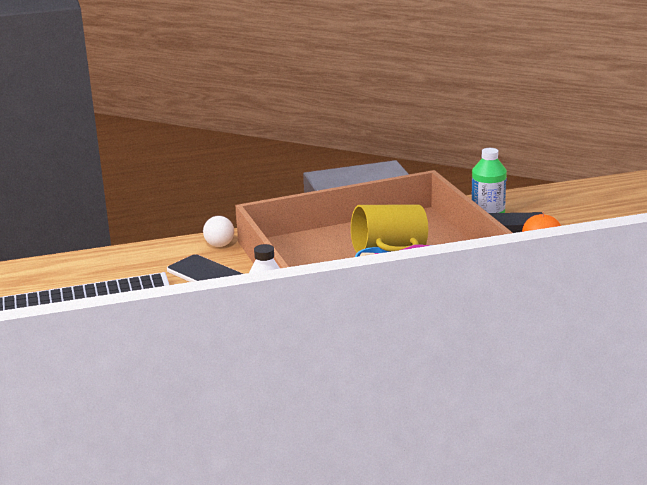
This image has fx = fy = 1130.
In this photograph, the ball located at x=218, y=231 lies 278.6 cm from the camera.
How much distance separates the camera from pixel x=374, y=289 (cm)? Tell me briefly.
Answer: 157 cm from the camera.
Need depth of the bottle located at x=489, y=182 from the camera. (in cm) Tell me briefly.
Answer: 287.2 cm from the camera.
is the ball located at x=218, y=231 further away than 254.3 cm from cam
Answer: yes
